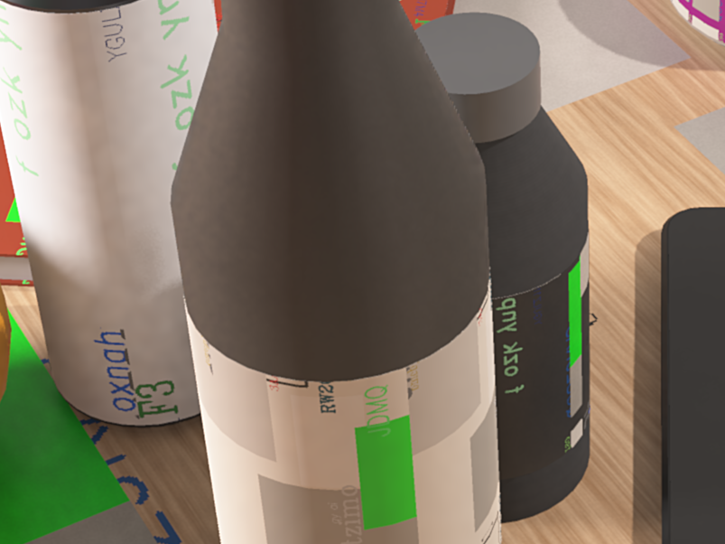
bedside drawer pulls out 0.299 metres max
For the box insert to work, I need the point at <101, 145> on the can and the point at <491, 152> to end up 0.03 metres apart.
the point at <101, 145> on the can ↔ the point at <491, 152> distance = 0.091 metres
